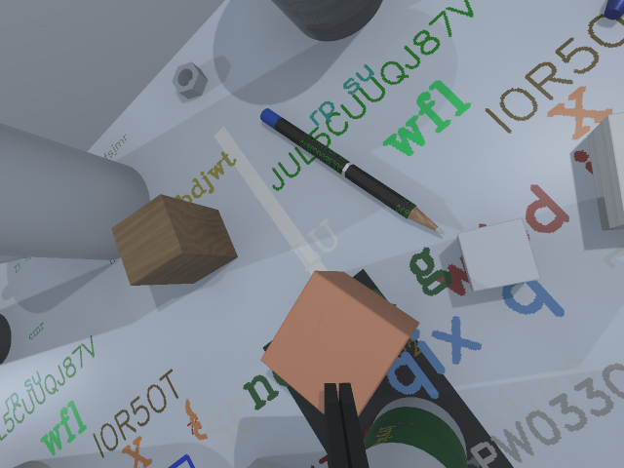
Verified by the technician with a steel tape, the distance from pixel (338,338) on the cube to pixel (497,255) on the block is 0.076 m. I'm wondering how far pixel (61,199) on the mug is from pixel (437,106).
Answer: 0.209 m
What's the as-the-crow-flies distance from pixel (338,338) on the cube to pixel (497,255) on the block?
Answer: 0.076 m
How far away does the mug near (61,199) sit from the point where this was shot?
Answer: 0.204 m
